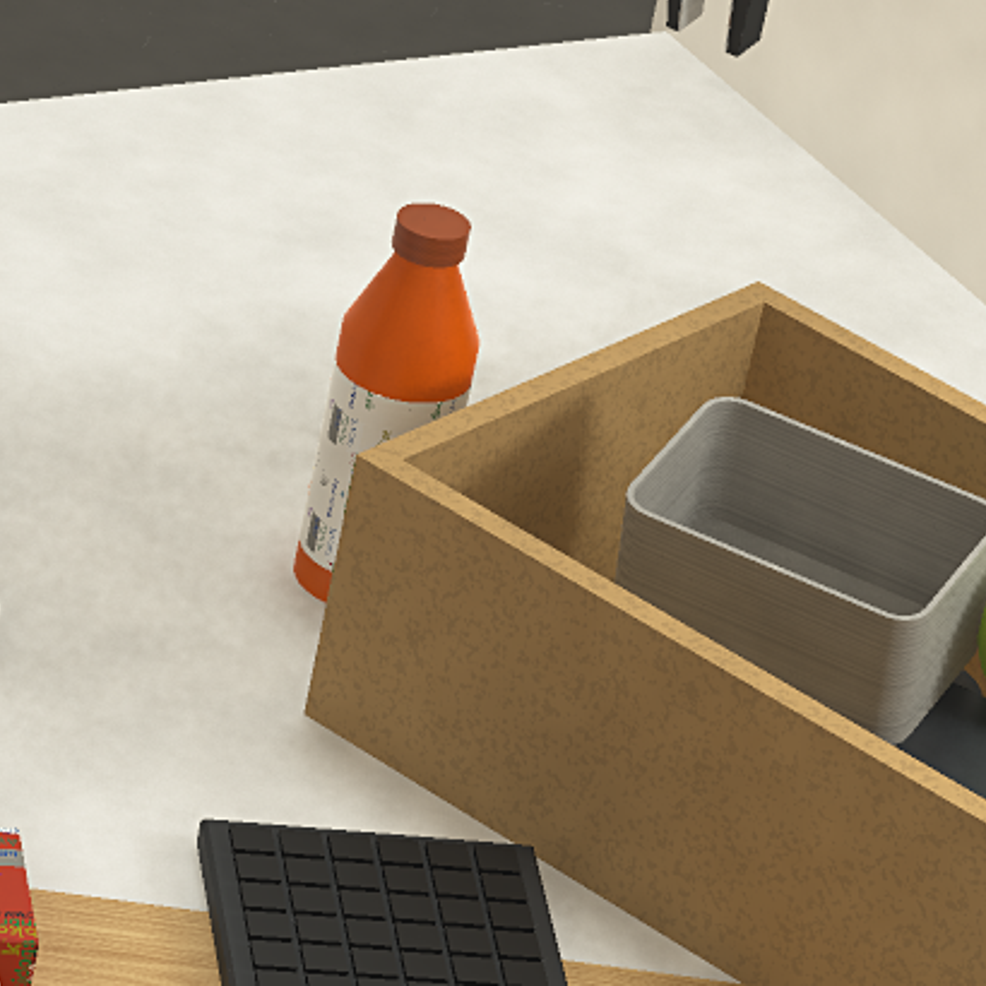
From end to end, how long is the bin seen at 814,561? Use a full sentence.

The true length of the bin seen at 814,561, not its pixel size, is 0.5 ft.

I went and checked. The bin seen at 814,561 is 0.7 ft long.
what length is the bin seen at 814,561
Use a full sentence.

The overall length of the bin seen at 814,561 works out to 0.7 ft.

